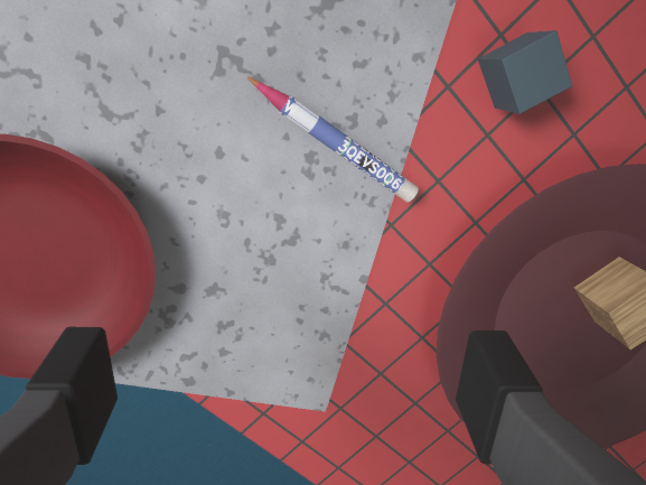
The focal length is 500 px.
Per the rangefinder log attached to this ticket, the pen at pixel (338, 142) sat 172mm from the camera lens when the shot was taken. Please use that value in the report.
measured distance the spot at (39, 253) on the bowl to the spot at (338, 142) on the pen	113mm.
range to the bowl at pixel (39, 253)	175mm.
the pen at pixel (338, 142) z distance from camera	172mm.
